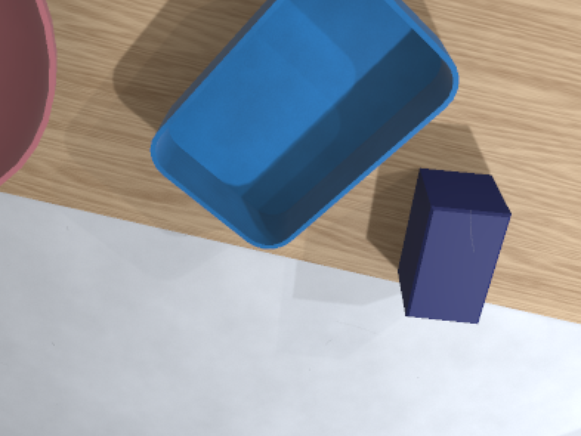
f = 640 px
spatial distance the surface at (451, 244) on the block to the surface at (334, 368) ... 6 inches.
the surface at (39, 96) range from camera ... 13 inches.
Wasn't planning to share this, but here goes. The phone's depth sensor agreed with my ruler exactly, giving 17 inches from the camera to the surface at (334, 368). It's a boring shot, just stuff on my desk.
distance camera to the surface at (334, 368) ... 17 inches.
